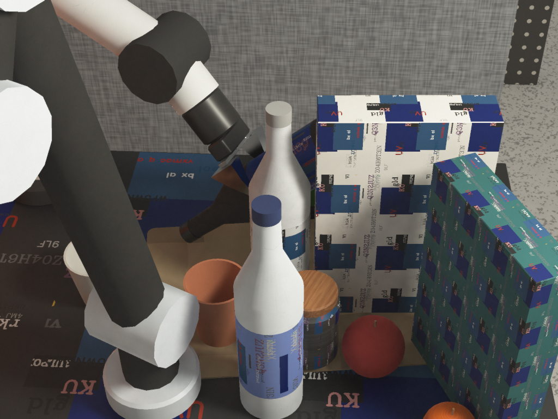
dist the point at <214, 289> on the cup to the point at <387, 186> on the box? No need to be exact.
11 inches
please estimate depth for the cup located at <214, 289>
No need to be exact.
45 inches
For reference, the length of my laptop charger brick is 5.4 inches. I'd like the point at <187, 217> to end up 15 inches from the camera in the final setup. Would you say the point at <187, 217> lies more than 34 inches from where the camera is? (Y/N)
Y
